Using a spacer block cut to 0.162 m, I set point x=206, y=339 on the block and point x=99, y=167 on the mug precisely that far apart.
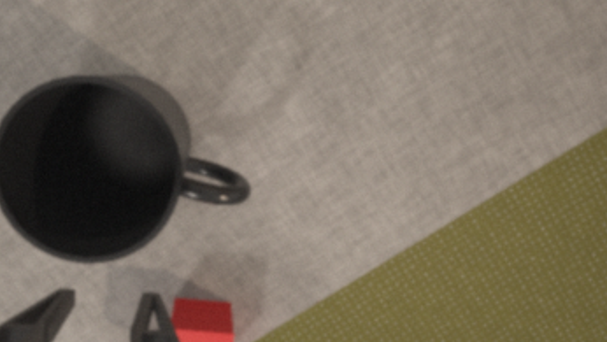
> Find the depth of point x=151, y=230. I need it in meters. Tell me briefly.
Along the camera's viewing axis, point x=151, y=230 is 0.257 m out.
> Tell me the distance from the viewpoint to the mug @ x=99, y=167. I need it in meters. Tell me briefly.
The scene depth at the mug @ x=99, y=167 is 0.349 m.
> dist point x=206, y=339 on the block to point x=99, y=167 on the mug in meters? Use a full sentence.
The vector from point x=206, y=339 on the block to point x=99, y=167 on the mug has a length of 0.162 m.
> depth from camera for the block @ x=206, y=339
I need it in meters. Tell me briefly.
The block @ x=206, y=339 is at a depth of 0.351 m.
